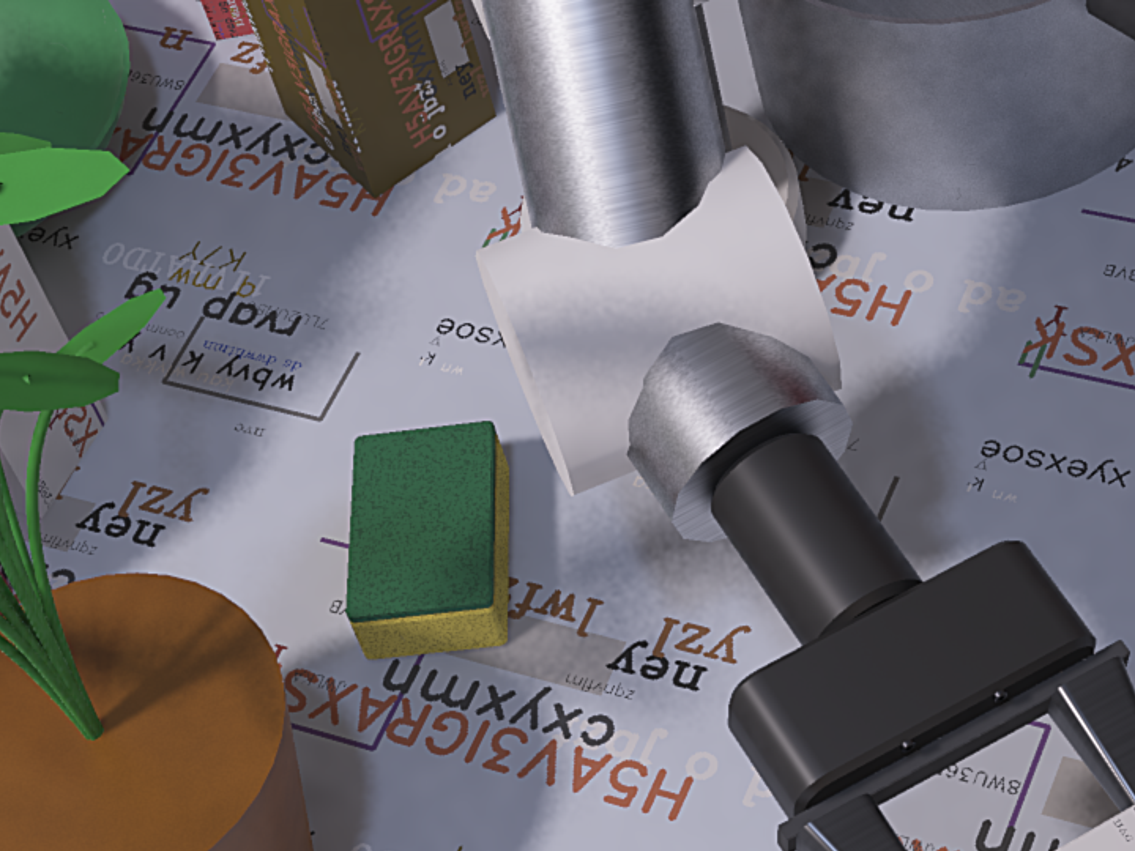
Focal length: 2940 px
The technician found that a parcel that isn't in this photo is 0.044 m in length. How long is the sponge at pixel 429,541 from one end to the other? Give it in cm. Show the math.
Depth ≈ 117.2 cm
Endpoints: (427, 427), (427, 653)
Size in pixels = 653 − 427 = 226 px
Actual size = depth × size in pixels ÷ focal length = 117.2 × 226 ÷ 2940 = 9.0 cm
